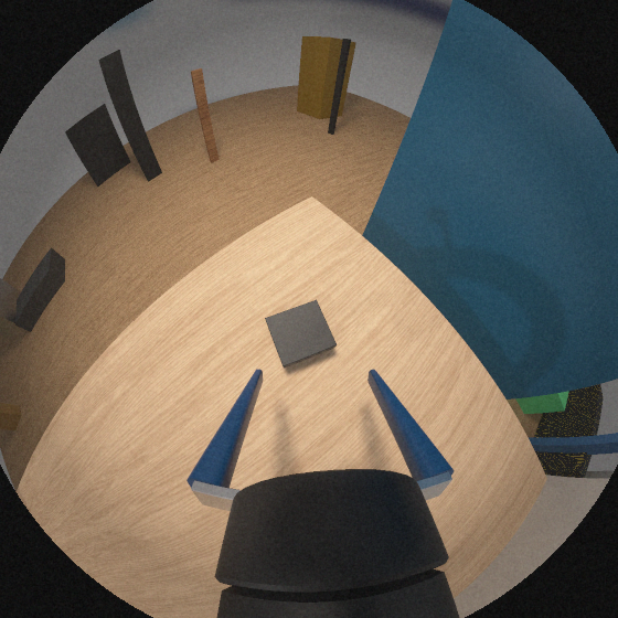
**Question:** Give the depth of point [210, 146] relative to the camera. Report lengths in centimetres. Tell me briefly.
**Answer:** That's 137cm.

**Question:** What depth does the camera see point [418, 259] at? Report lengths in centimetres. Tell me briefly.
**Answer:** 64cm from the camera.

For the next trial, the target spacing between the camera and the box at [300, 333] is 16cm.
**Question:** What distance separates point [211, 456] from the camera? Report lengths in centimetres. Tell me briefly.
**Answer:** It's about 8cm away.

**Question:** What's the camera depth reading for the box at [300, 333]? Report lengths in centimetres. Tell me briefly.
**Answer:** Approximately 25cm.

